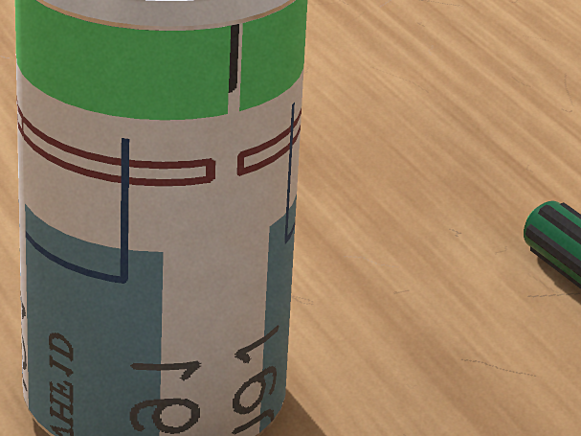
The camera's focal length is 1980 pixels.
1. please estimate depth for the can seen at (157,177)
43 cm.
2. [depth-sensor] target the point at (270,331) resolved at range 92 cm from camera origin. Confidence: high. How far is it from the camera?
92 cm.
